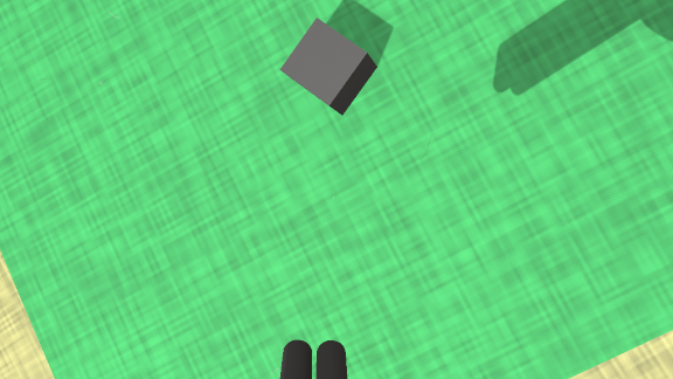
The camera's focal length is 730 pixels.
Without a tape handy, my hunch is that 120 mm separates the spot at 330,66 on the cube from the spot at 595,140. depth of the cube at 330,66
The depth is 283 mm.
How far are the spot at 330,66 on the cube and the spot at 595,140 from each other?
approx 108 mm
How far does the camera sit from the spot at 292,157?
Approximately 310 mm.
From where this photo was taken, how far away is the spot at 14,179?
338 mm from the camera.
